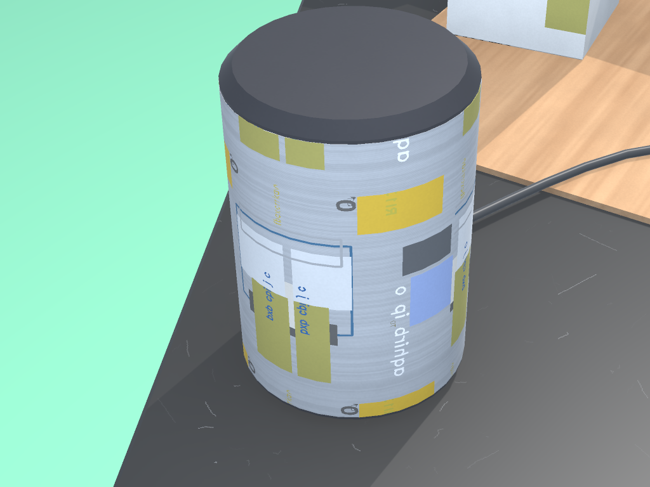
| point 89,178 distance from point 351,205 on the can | 1285 mm |
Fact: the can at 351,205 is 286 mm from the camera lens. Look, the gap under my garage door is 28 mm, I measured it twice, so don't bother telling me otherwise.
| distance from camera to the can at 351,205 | 286 mm |
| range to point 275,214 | 295 mm |
